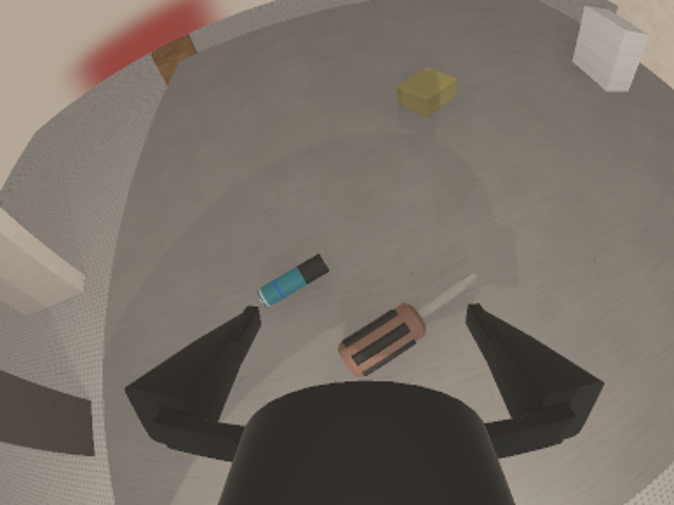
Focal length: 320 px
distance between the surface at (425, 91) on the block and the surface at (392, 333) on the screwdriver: 23.1 cm
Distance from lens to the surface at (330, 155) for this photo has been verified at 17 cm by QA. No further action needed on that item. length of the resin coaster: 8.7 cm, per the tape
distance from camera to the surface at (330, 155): 17 cm
